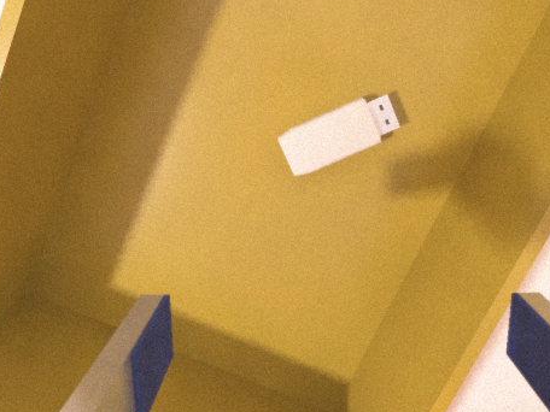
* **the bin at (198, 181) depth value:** 20.4 centimeters
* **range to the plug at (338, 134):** 18.5 centimeters
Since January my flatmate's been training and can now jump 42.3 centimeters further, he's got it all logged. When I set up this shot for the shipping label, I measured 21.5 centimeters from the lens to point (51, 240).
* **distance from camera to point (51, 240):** 21.5 centimeters
